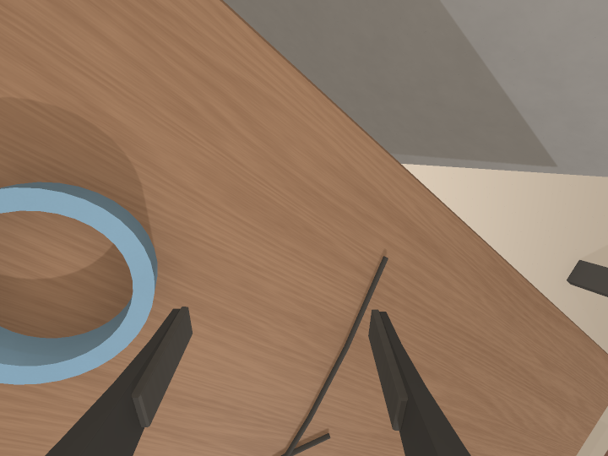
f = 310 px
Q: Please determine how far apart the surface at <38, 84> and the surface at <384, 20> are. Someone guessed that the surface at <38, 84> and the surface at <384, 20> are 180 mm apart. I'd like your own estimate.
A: 623 mm
